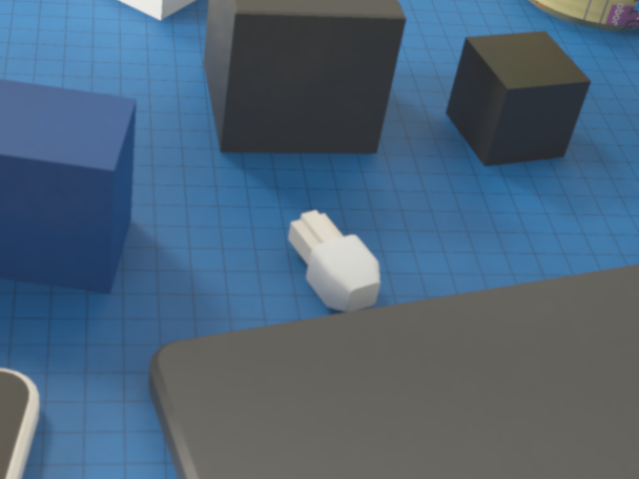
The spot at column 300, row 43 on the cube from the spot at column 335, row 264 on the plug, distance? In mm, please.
76 mm

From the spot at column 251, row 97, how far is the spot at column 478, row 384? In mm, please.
123 mm

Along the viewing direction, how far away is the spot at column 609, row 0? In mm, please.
461 mm

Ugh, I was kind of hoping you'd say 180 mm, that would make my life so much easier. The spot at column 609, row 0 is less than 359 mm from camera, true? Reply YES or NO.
NO

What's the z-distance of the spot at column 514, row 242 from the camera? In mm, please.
362 mm

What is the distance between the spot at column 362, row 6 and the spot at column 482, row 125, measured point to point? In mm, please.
65 mm

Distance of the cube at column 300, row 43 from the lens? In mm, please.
352 mm

